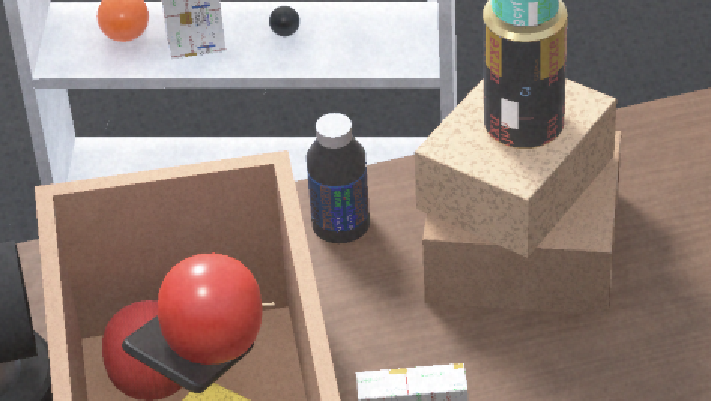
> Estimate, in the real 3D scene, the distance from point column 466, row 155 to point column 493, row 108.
Approximately 0.05 m
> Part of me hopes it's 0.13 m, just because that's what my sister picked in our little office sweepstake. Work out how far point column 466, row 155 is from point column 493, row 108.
Approximately 0.05 m
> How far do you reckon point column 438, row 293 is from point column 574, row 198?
Approximately 0.14 m
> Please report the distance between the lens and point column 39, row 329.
Approximately 1.85 m
